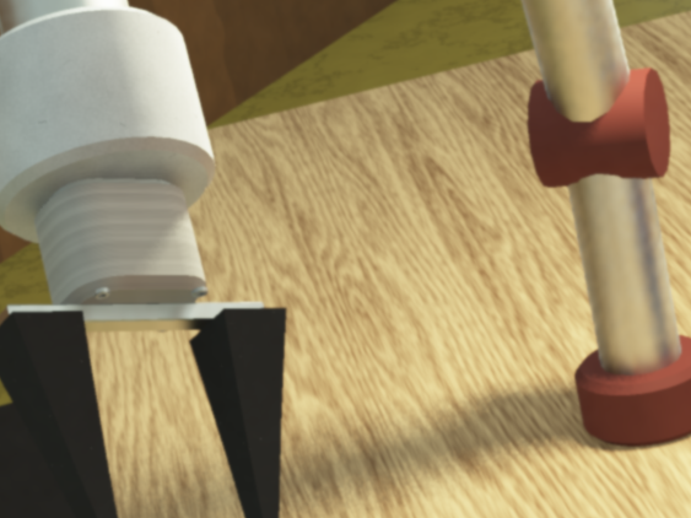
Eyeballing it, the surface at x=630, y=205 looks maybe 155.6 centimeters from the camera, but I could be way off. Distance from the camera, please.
about 122.3 centimeters

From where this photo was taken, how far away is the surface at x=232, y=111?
about 493 centimeters

